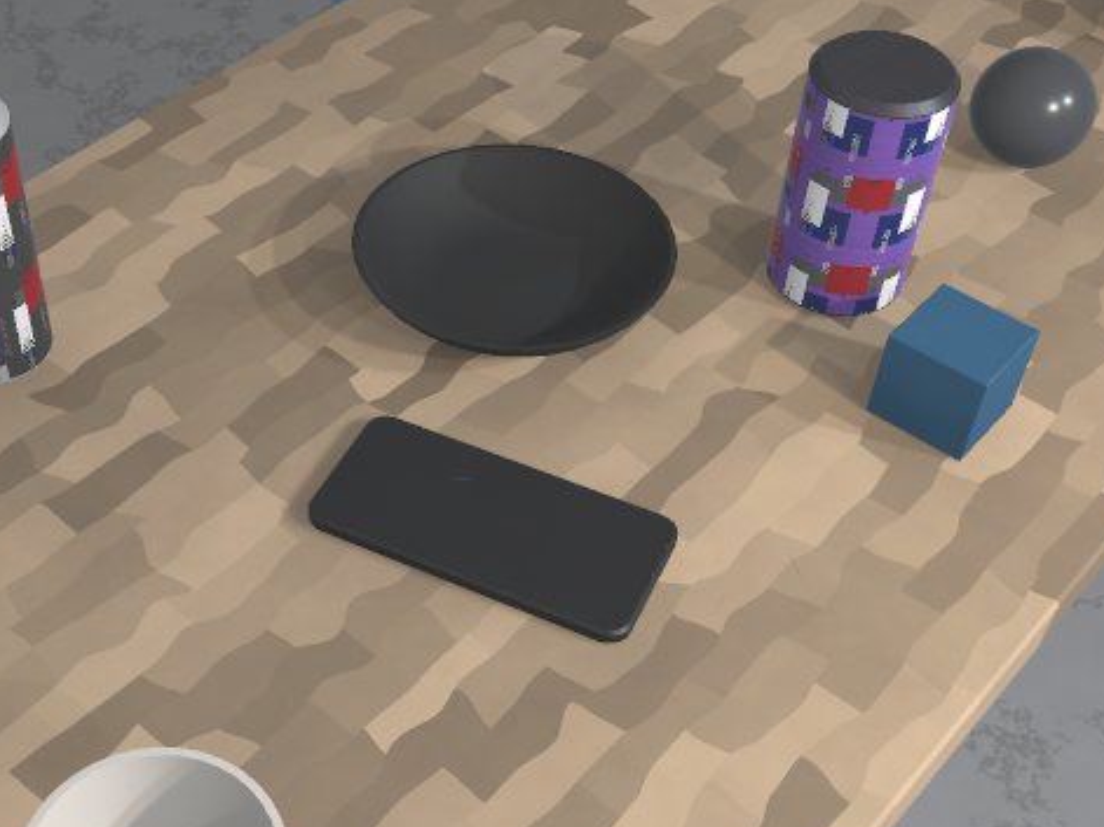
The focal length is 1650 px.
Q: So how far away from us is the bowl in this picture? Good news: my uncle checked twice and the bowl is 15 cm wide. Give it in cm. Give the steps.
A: Actual span = 15.0 cm (given)
Edges: (352, 238), (674, 262)
Apparent span = sqrt((674 - 352)^2 + (262 - 238)^2) = 323 px
Distance = focal length * actual span / apparent span = 1650 * 15.0 / 323 = 76.6 cm
